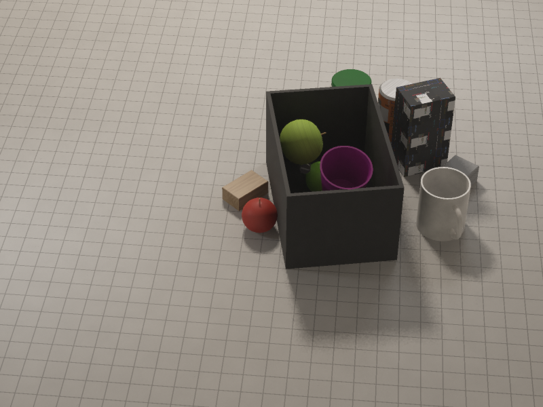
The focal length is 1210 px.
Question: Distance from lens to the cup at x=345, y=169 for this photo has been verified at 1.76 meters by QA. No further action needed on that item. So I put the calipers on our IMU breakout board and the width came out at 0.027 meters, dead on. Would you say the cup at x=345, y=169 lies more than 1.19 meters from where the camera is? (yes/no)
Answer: yes

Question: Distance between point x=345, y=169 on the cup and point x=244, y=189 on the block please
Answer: 0.18 meters

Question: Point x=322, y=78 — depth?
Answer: 2.13 meters

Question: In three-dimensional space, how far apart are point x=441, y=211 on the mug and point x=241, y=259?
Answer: 0.3 meters

